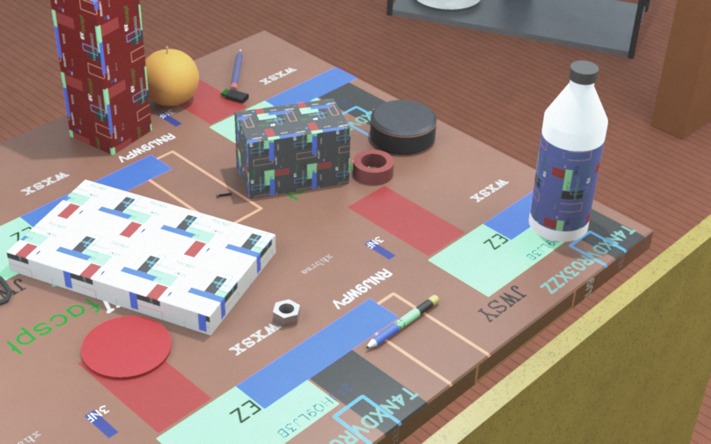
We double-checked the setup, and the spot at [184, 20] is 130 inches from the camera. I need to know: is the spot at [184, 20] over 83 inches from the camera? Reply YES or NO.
YES
